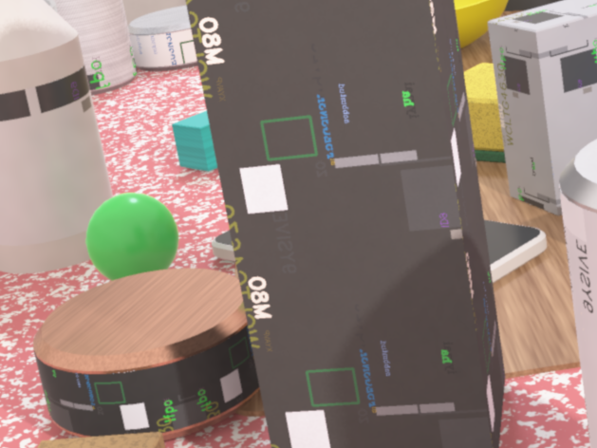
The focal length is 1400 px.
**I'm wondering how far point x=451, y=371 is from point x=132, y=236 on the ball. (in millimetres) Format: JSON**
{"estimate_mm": 236}

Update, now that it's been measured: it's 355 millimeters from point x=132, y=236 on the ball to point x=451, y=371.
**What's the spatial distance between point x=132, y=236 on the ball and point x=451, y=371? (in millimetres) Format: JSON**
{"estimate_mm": 355}

